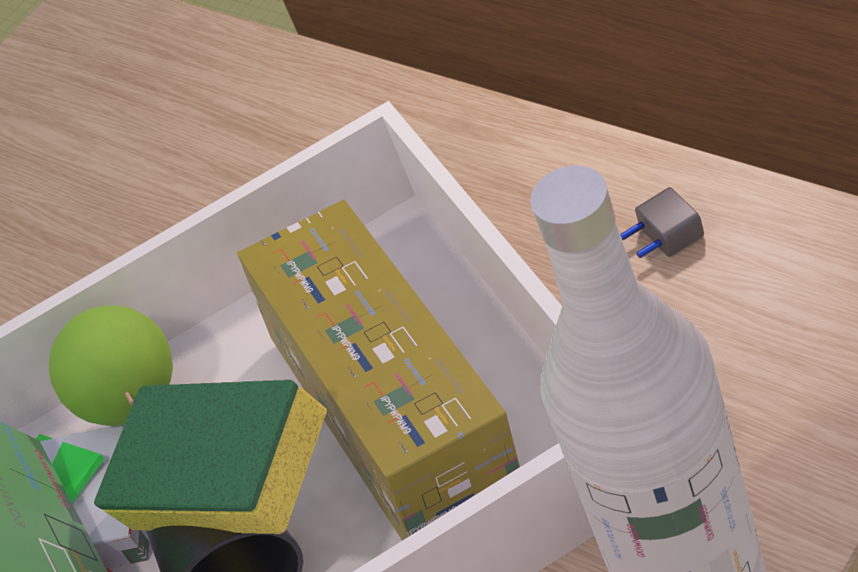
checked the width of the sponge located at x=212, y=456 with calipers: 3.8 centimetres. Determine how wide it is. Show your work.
Physical size ≈ 3.8 cm (given)
No estimate is needed, so the answer is 3.8 cm.
